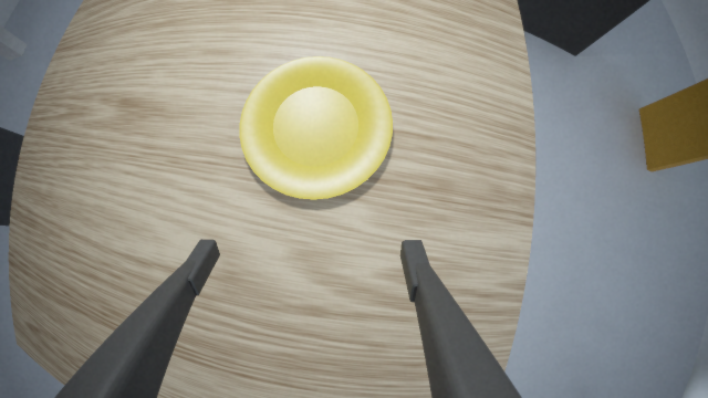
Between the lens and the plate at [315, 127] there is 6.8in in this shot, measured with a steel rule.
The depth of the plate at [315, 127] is 6.8in.
